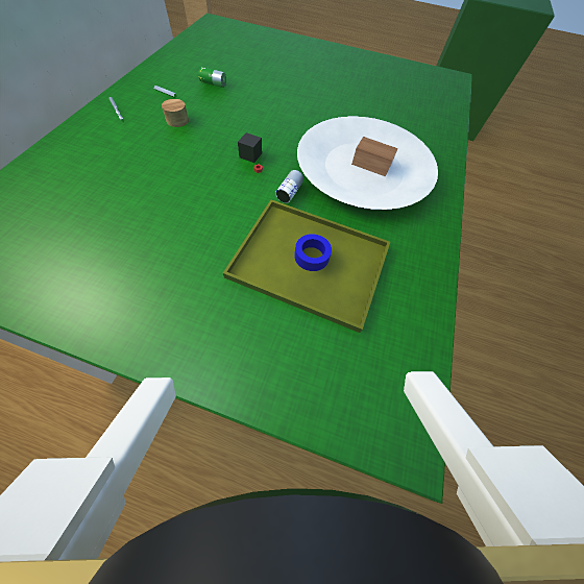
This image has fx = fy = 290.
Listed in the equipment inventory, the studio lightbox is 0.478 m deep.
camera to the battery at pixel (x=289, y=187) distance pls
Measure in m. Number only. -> 0.437
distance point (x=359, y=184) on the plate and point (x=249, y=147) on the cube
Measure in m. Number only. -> 0.192
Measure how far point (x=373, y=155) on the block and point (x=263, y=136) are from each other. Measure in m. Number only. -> 0.209
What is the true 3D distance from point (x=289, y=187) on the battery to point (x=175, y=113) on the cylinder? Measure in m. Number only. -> 0.269
